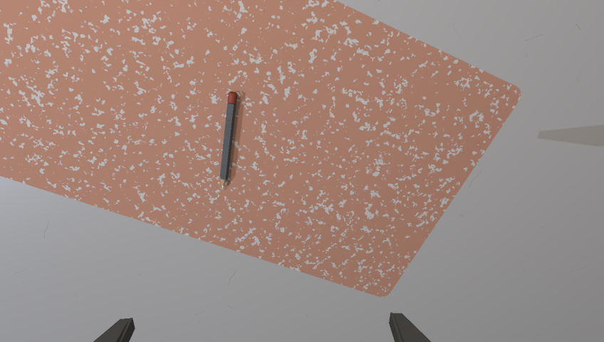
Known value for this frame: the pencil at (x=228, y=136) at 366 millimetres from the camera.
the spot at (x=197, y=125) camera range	369 millimetres.
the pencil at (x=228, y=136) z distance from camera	366 millimetres.
